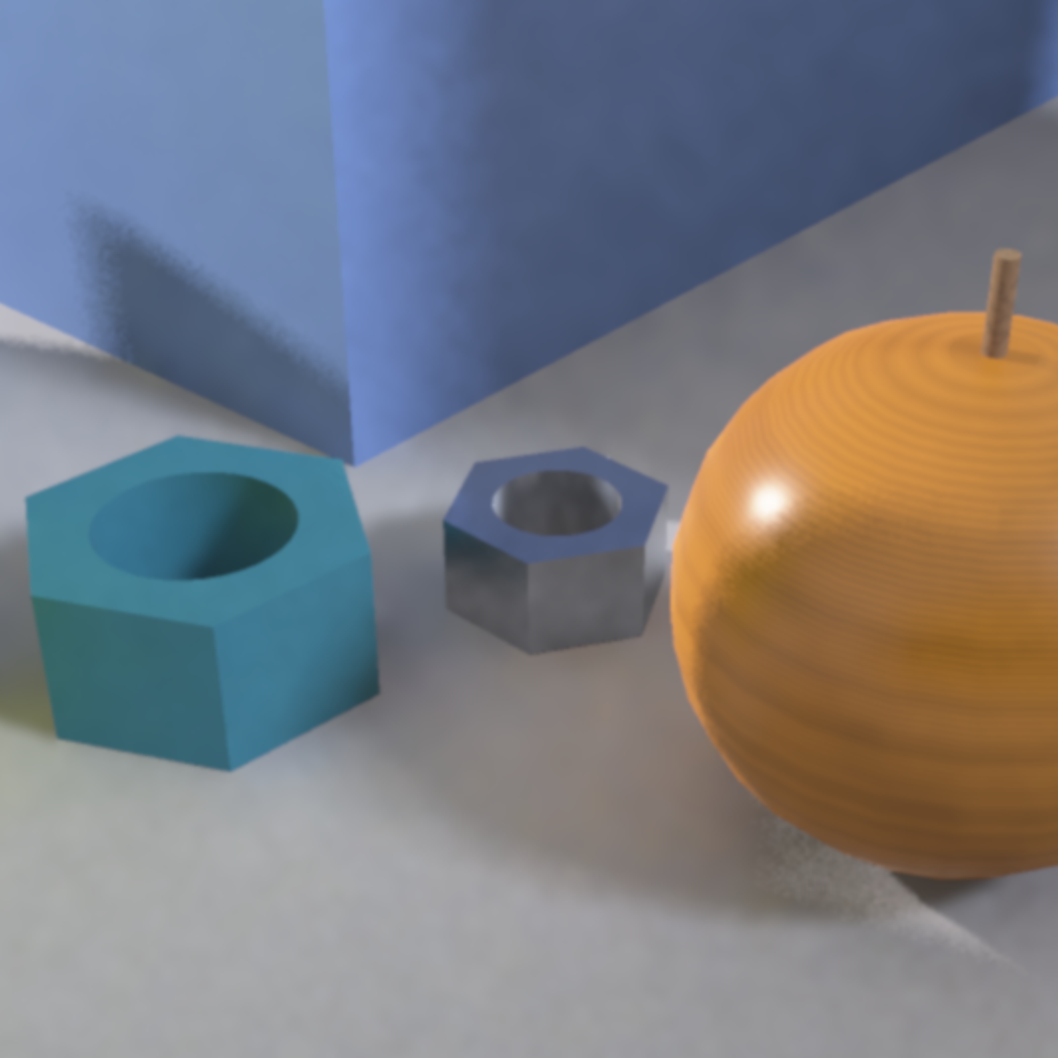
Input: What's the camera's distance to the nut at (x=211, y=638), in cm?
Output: 22.2cm
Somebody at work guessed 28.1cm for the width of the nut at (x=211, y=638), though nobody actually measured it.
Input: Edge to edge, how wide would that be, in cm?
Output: 3.8cm
